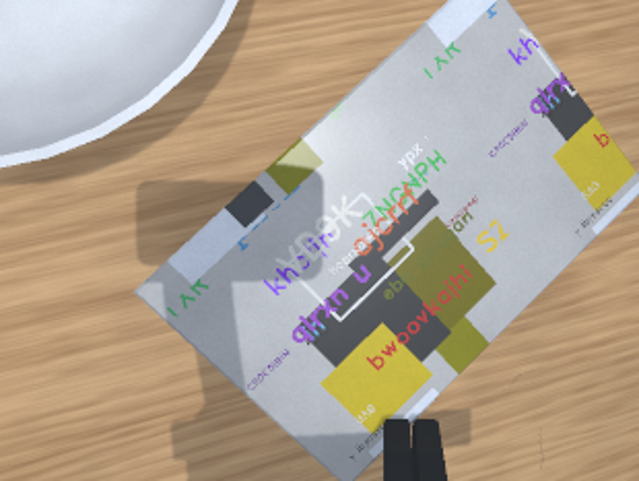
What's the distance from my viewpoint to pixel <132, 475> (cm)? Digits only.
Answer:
22.3
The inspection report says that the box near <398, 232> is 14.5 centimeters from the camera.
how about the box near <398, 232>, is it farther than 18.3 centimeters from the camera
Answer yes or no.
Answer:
no
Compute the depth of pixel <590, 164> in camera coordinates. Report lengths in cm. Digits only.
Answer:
14.8
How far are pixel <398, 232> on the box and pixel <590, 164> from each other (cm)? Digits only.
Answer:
6.1
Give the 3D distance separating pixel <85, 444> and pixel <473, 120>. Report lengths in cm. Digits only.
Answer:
19
